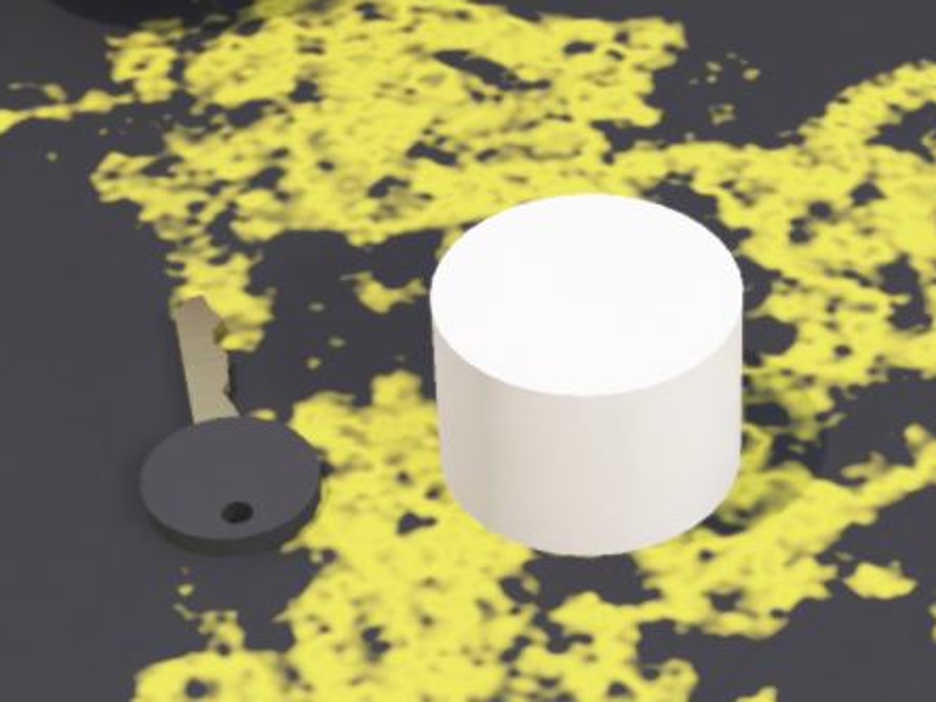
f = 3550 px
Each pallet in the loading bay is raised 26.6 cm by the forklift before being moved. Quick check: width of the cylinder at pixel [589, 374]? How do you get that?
Distance from the camera ≈ 43.4 cm
Edge pixels: (437, 375), (741, 375)
Span in the image = 741 - 437 = 304 px
Physical span = distance from the camera * span in the image / focal length = 43.4 * 304 / 3550 = 3.7 cm
